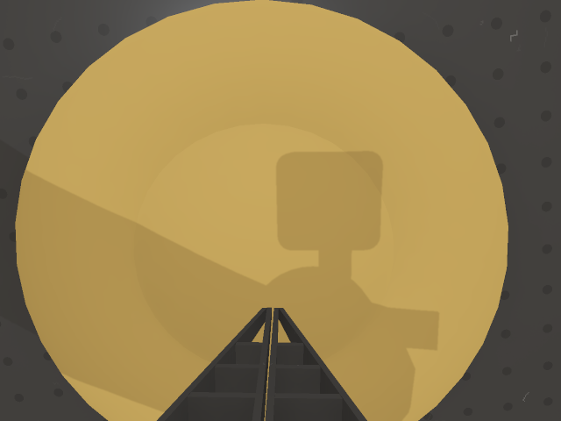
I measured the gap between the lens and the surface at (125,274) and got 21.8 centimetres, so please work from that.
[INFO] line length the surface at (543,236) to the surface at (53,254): 27.9 centimetres
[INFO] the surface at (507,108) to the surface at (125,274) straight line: 23.5 centimetres
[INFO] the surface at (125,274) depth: 21.8 centimetres
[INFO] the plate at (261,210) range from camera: 21.3 centimetres
